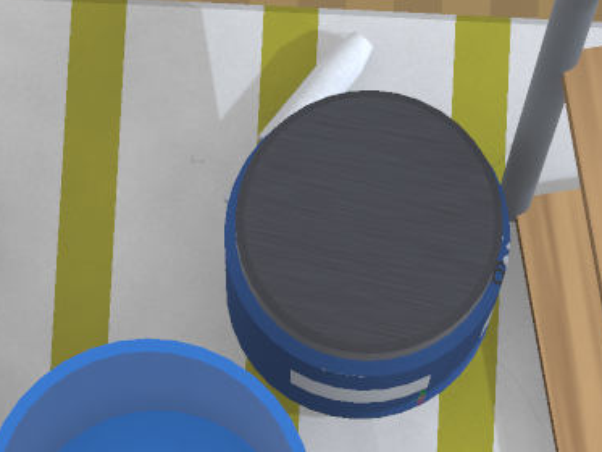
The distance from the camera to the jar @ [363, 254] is 41.2 inches.
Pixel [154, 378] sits 42.6 inches from the camera.
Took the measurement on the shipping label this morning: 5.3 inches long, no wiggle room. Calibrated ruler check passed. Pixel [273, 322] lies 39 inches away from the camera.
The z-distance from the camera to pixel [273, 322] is 39 inches.
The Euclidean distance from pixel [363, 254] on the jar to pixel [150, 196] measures 4.3 inches.
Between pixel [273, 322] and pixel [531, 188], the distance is 3.1 inches.
